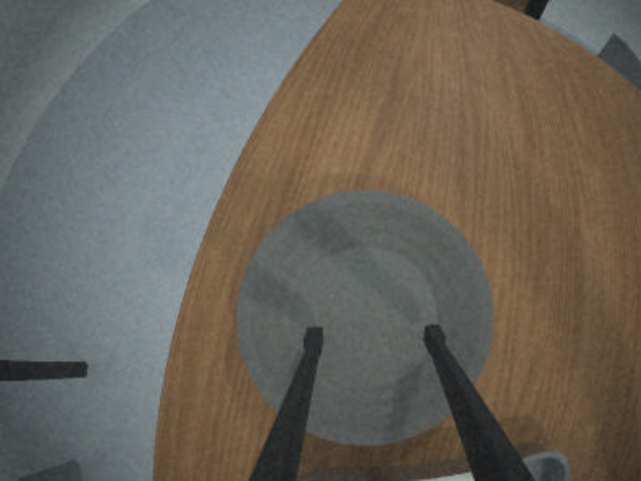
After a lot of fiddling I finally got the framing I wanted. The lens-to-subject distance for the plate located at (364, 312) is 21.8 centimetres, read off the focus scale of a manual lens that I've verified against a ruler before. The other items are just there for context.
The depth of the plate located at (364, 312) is 21.8 centimetres.
